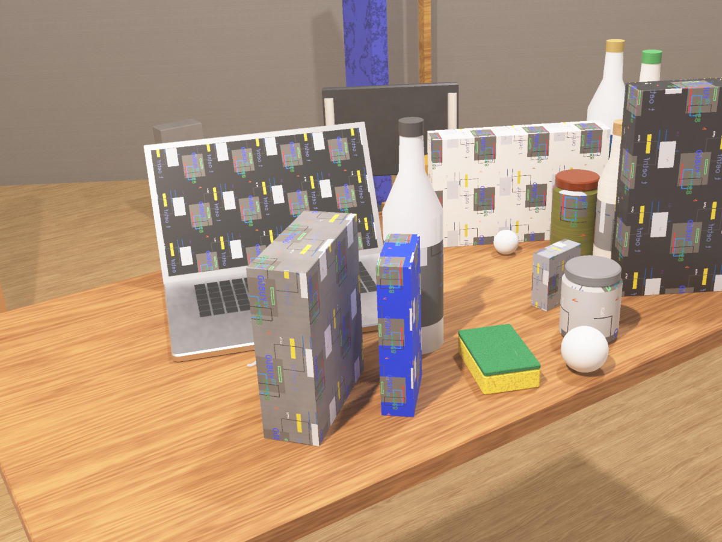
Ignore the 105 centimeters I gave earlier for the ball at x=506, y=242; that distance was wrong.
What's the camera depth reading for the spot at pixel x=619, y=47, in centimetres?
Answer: 144.5
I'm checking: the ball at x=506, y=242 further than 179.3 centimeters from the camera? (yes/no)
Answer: No
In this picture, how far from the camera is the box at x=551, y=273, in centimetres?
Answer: 120.1
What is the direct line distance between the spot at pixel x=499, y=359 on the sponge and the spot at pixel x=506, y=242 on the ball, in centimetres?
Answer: 37.9
